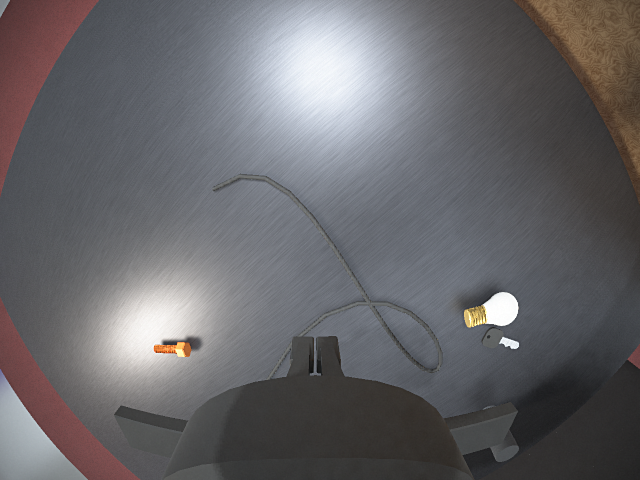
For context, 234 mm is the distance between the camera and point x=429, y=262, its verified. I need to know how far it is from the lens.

234 mm

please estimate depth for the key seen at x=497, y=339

~235 mm

